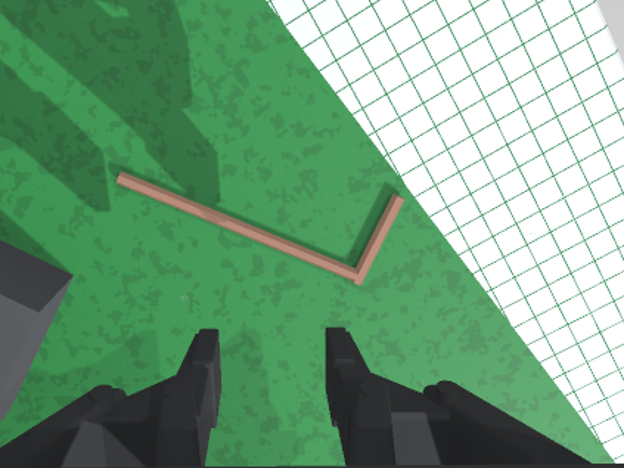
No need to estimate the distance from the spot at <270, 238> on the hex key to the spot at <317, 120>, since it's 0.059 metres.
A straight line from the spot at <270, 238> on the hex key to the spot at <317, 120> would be 0.059 metres long.
